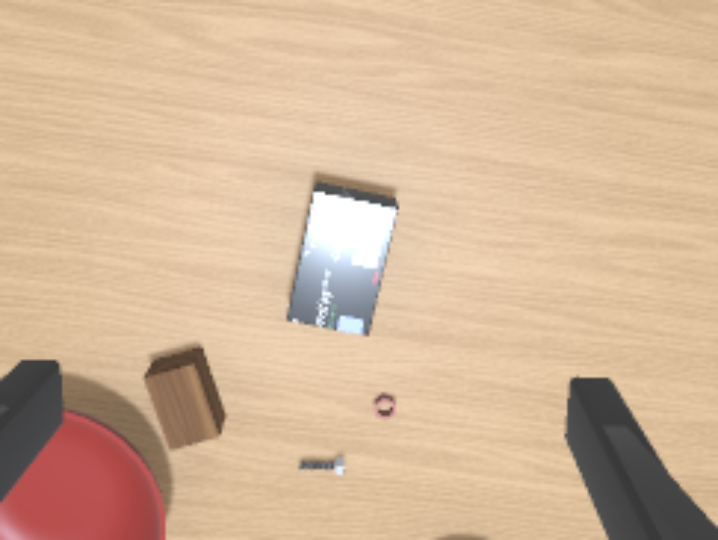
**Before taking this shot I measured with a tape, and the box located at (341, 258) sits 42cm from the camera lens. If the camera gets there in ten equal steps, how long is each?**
4.2cm

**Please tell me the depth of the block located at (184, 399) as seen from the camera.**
44.6cm

